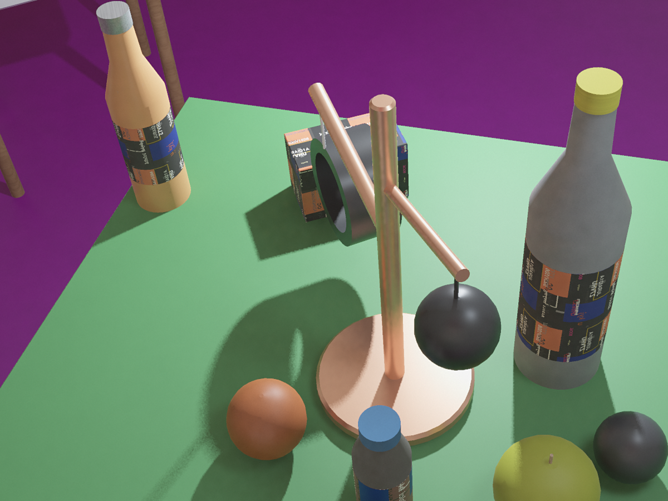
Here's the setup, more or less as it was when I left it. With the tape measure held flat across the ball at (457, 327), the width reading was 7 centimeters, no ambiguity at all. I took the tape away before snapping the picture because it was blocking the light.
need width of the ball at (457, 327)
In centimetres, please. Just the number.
7
